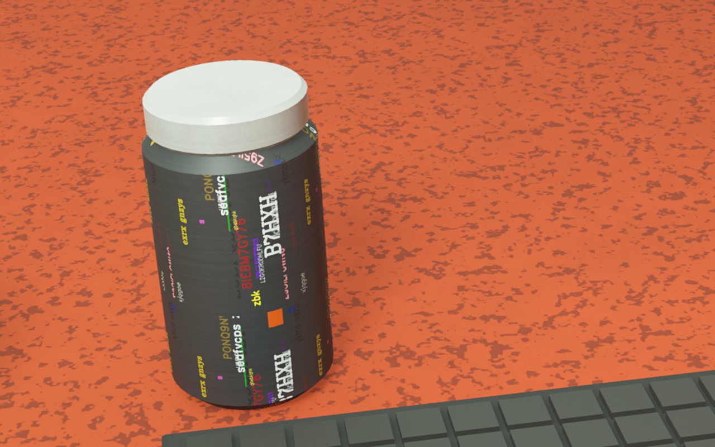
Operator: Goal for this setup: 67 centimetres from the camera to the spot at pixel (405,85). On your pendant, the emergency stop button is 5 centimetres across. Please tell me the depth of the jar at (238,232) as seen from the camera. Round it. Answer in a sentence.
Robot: The jar at (238,232) has a depth from the camera of 50 centimetres.
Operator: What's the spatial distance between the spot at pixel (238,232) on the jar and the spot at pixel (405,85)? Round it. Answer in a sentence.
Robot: The straight-line distance between the spot at pixel (238,232) on the jar and the spot at pixel (405,85) is 36 centimetres.
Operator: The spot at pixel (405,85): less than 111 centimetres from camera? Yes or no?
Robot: yes
